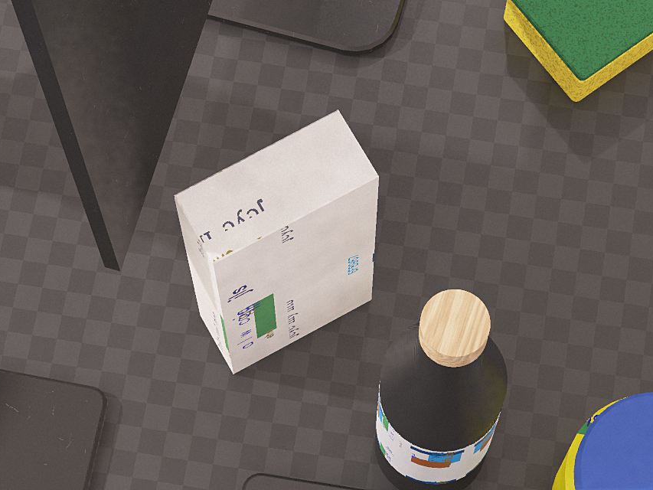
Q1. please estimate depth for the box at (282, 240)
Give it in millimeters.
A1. Looks like 924 millimeters.

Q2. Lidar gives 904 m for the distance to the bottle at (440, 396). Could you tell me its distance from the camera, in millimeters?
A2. That 904 m doesn't fit this picture. I'd estimate 904 millimeters.

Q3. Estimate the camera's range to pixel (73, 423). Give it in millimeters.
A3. Approximately 1069 millimeters.

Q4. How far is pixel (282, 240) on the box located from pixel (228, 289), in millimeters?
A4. I get 42 millimeters.

